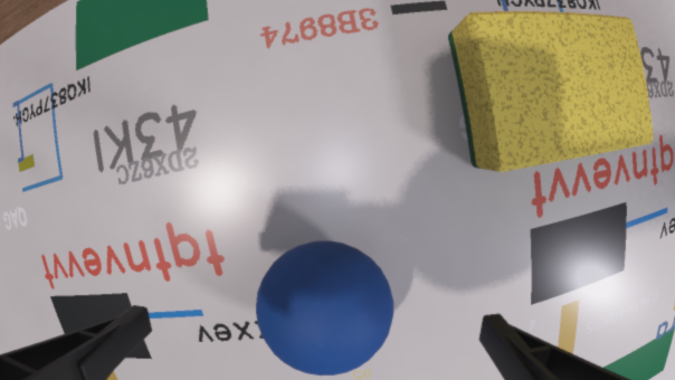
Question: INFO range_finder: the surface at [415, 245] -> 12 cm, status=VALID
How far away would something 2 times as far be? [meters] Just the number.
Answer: 0.24

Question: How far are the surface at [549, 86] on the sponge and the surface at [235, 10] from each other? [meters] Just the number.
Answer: 0.11

